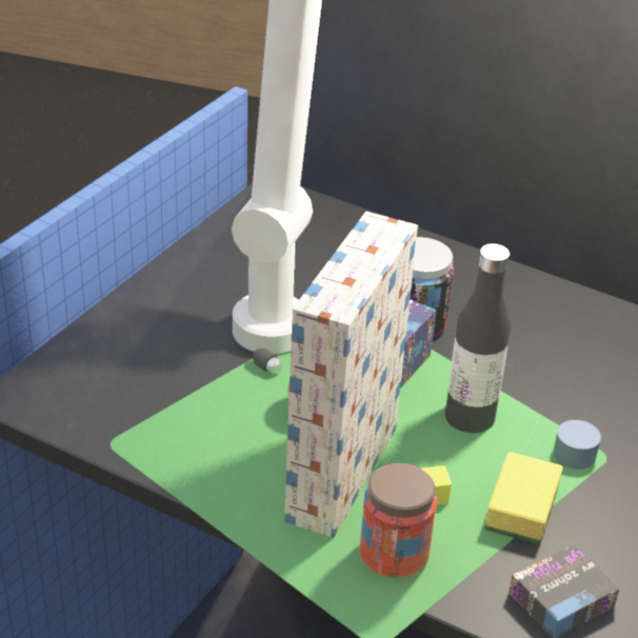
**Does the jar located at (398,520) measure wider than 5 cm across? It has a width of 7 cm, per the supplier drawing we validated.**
Yes

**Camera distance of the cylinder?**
Approx. 149 cm

